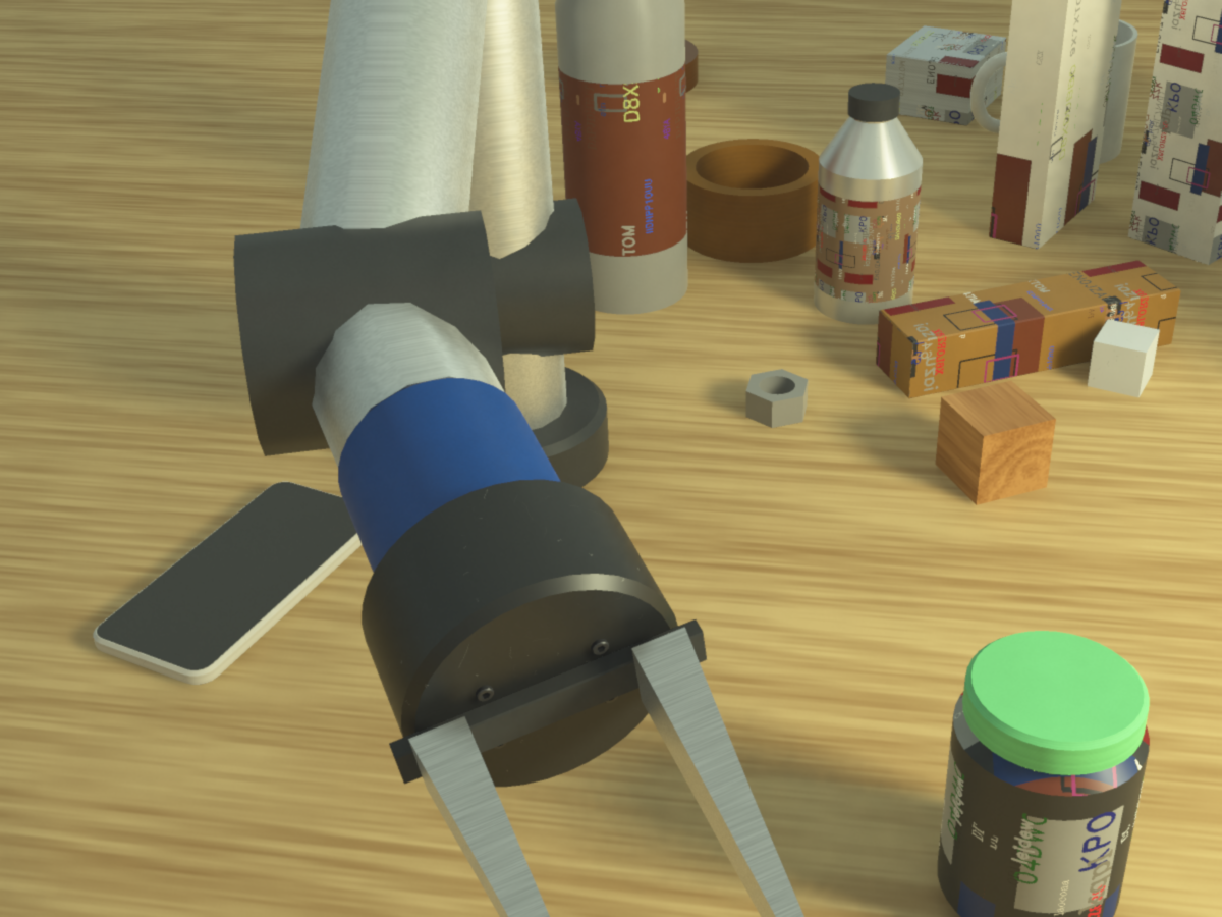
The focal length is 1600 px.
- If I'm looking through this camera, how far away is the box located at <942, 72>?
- around 123.3 cm
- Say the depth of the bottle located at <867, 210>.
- around 94.1 cm
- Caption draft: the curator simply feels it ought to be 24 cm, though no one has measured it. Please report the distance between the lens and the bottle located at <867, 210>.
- around 94.1 cm
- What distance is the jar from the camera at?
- around 53.5 cm
